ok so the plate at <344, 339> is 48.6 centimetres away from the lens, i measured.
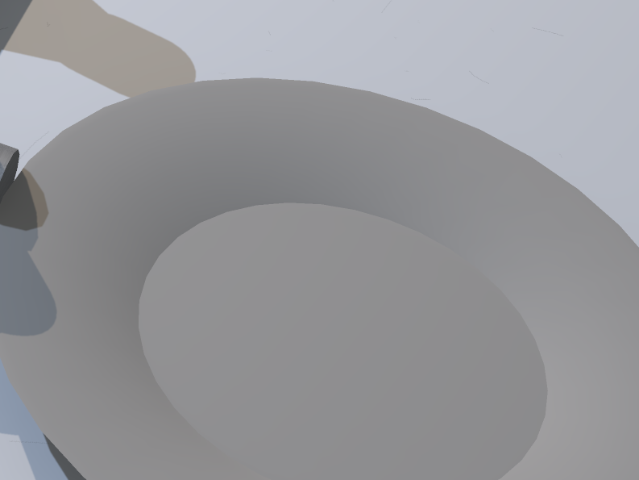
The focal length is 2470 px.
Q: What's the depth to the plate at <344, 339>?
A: 48.6 centimetres
